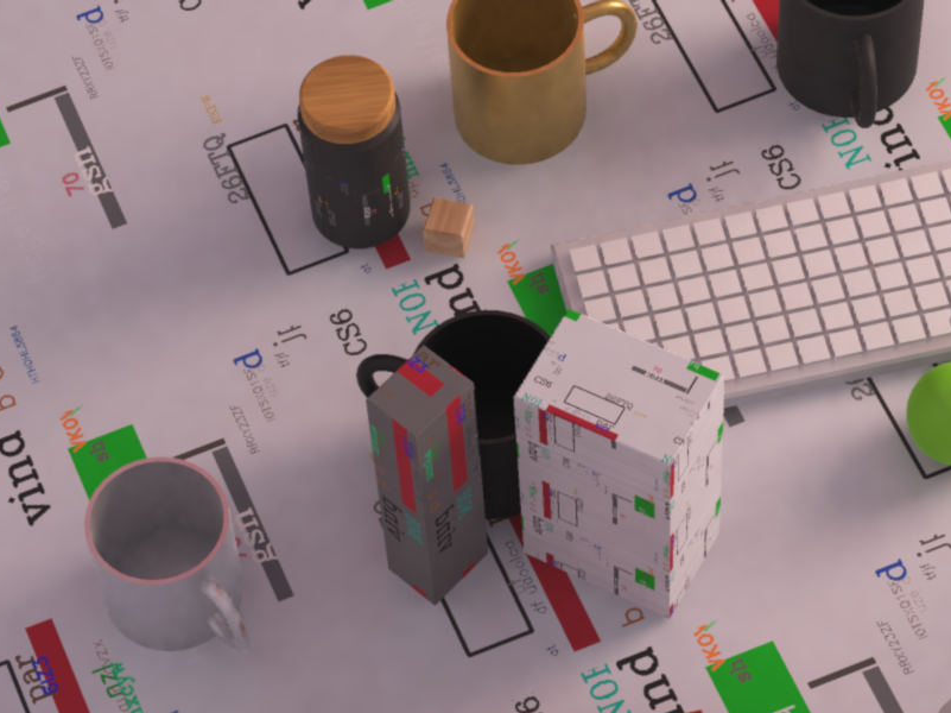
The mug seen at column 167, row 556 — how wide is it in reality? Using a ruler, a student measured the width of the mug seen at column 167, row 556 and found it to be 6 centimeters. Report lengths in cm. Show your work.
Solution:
Real size ≈ 6.0 cm (given)
So the width is 6.0 cm.
